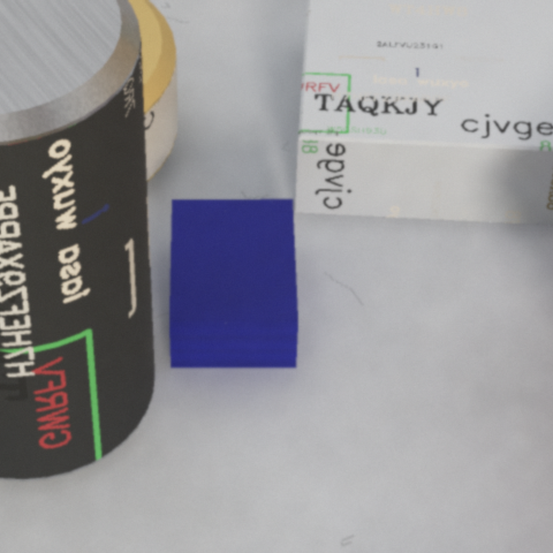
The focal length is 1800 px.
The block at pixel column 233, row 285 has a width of 0.033 m.
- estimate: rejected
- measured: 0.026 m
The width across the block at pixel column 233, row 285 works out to 0.026 m.
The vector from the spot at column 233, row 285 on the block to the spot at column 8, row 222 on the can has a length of 0.082 m.
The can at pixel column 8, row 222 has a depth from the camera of 0.3 m.
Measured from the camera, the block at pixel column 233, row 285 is 0.369 m away.
